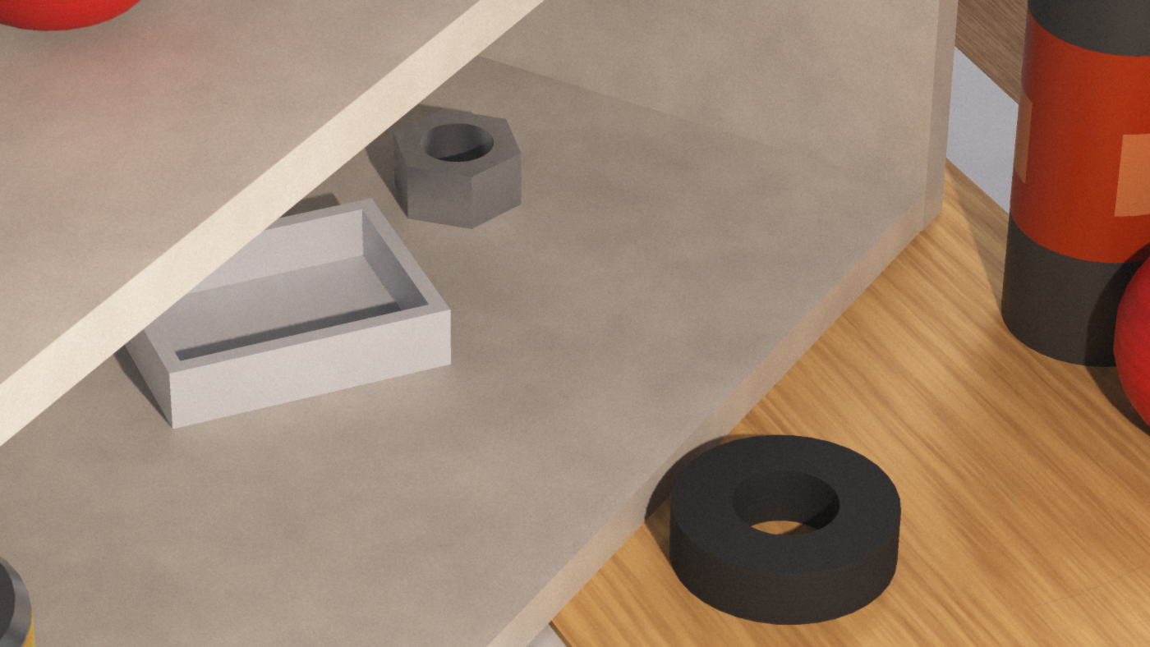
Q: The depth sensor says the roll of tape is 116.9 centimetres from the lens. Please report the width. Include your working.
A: Depth ≈ 116.9 cm (your figure)
Edge pixels: (669, 529), (899, 529)
Size in pixels = 899 - 669 = 230 px
Focal length ≈ 3760 px
Actual size = depth × size in pixels / focal length = 116.9 × 230 / 3760 = 7.2 cm
